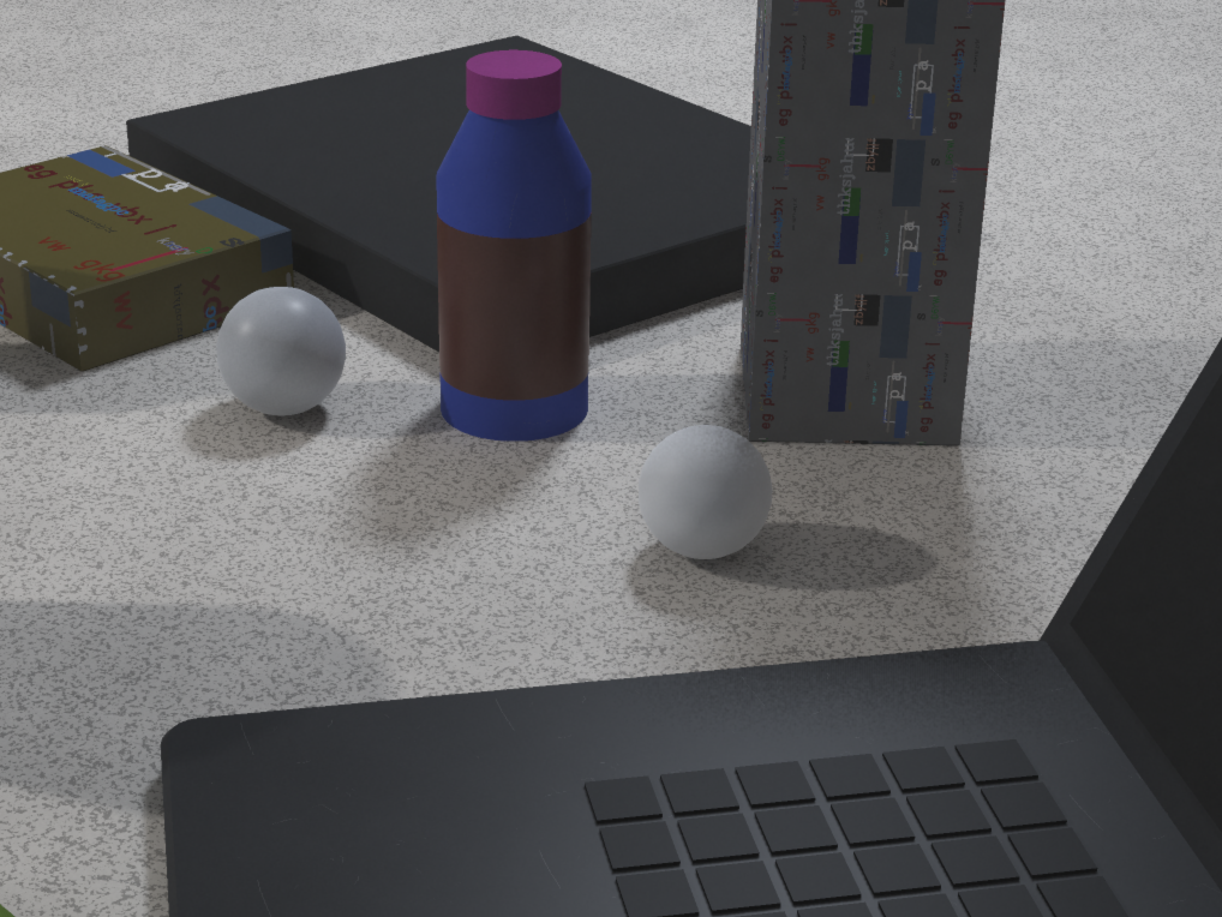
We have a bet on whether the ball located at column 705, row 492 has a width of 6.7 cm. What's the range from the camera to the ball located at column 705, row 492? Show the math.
True span ≈ 3.9 cm
Edges: (639, 492), (771, 492)
Apparent span = 771 − 639 = 132 px
Focal length ≈ 2280 px
Distance = focal length × true span / apparent span = 2280 × 3.9 / 132 = 67.4 cm
